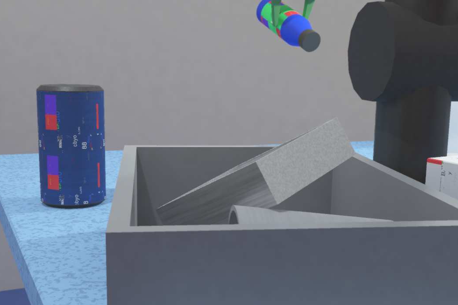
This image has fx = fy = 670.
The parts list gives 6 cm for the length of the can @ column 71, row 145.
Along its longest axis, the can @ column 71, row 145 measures 6 cm.
